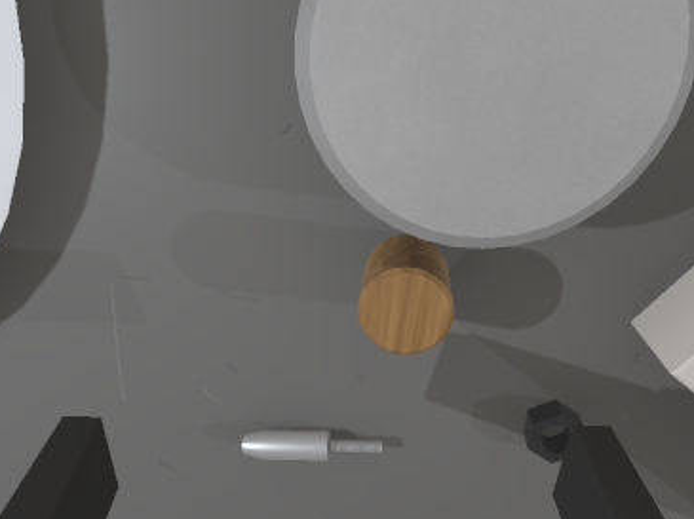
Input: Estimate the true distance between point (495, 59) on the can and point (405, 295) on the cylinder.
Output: It's about 6 cm.
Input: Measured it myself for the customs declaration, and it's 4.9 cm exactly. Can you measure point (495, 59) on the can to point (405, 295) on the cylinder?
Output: Based on your figure, 4.9 cm.
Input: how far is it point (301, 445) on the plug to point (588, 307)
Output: It comes to 8.2 cm.
